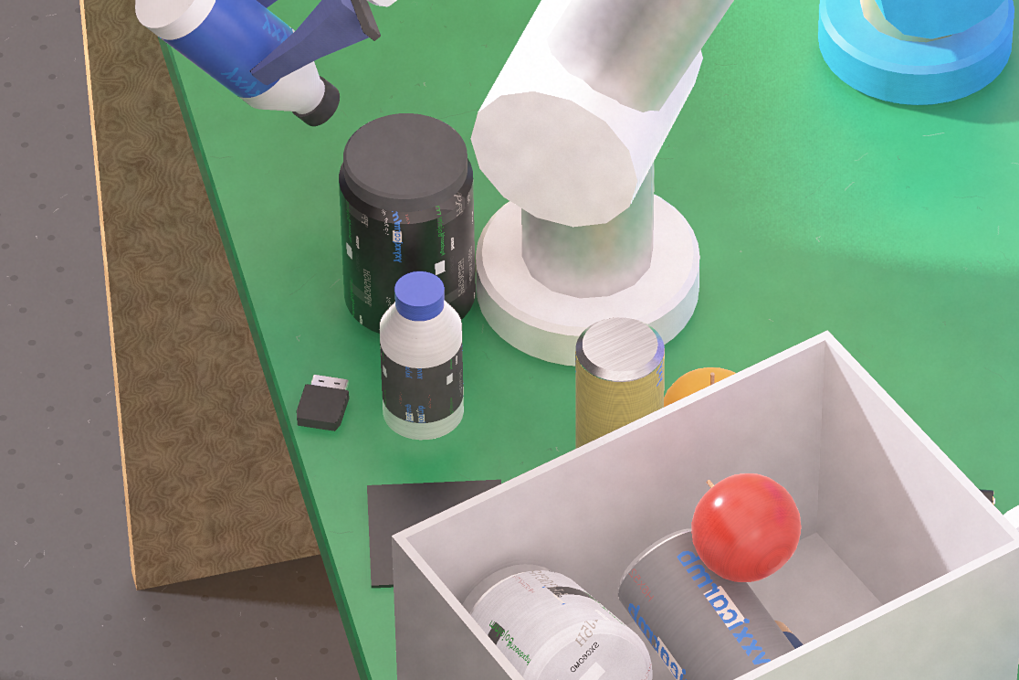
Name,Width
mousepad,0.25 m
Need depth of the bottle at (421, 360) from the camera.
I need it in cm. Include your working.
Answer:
True size ≈ 5.0 cm
Opposite edges: (381, 356), (462, 354)
Size in pixels = √((462 - 381)² + (356 - 354)²) = 81 px
Focal length ≈ 5380 px
Depth = focal length · true size / size in pixels = 5380 · 5.0 / 81 = 332.1 cm
